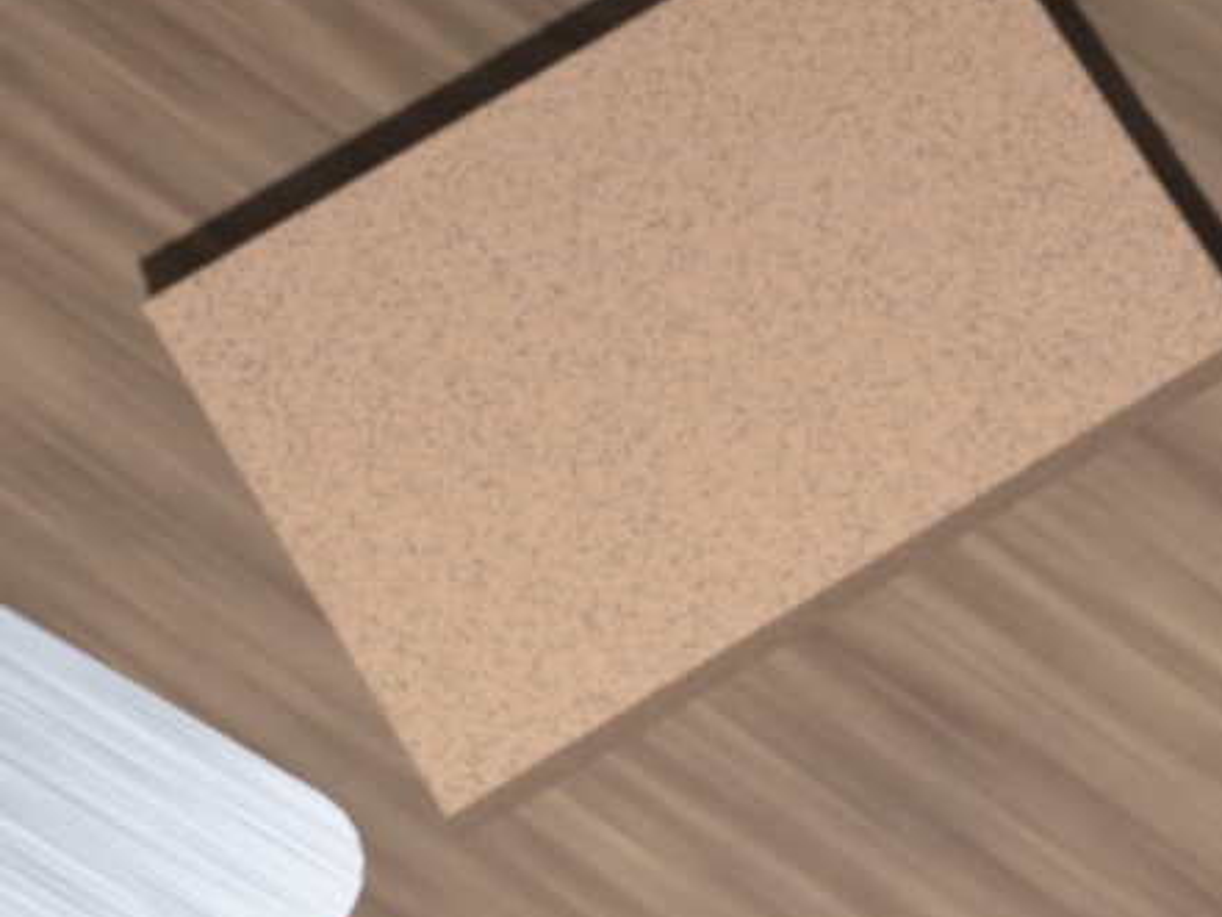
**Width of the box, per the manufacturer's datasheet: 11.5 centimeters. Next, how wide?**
11.5 centimeters.

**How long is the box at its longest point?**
About 17.3 centimeters.

